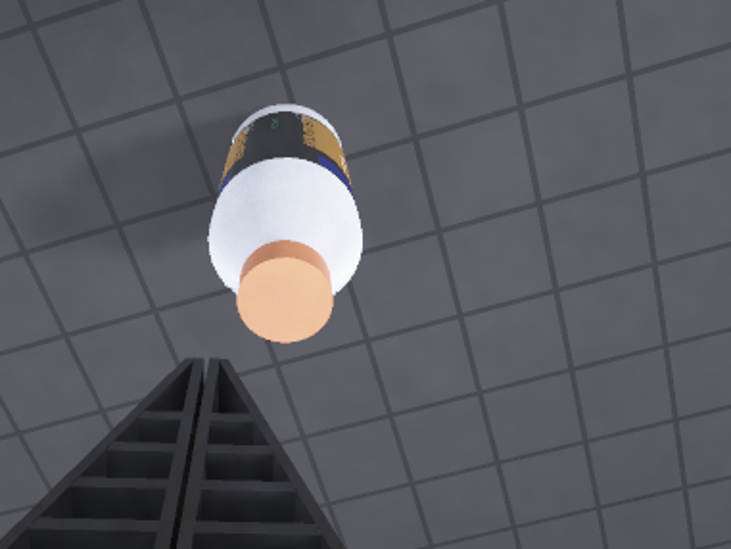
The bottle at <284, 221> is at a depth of 23.6 cm.
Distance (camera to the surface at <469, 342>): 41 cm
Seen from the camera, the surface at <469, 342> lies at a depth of 41 cm.
